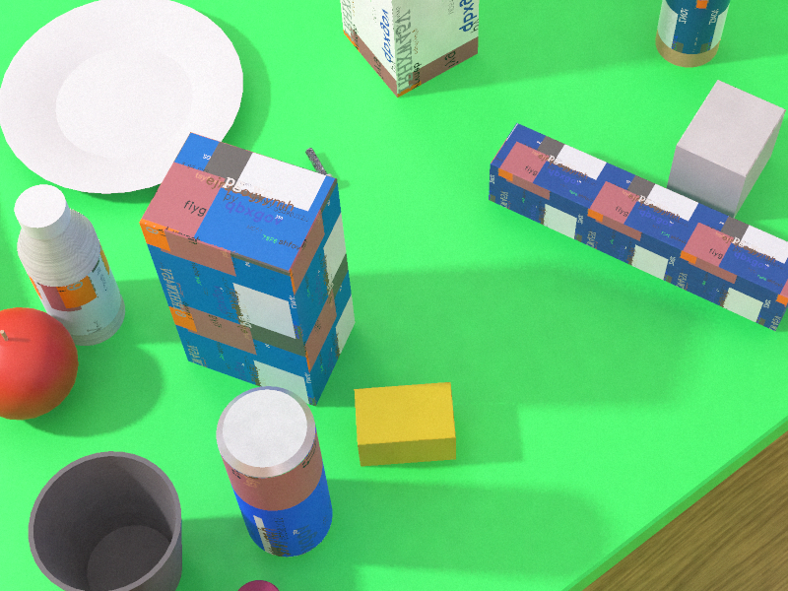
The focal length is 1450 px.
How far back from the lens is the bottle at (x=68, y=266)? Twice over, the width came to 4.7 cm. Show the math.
Real size ≈ 4.7 cm (from the question)
Endpoints: (31, 281), (102, 248)
Size in pixels = √((102 - 31)² + (281 - 248)²) = 78 px
Depth = focal length × real size / size in pixels = 1450 × 4.7 / 78 = 87.4 cm
